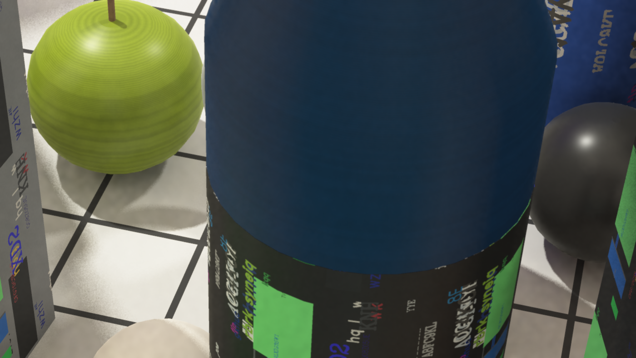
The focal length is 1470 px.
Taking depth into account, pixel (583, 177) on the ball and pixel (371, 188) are 8.5 in apart.
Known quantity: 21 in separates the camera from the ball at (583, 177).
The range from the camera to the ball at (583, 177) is 21 in.
